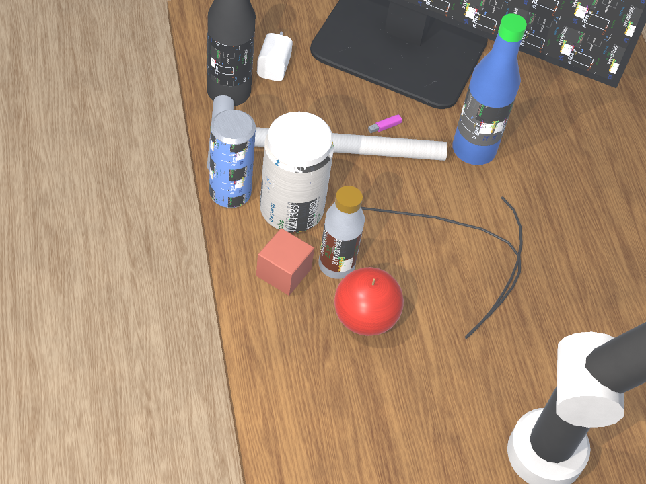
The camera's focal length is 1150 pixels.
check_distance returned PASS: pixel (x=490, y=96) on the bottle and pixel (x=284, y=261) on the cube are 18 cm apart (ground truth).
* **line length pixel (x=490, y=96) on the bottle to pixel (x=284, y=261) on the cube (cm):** 18
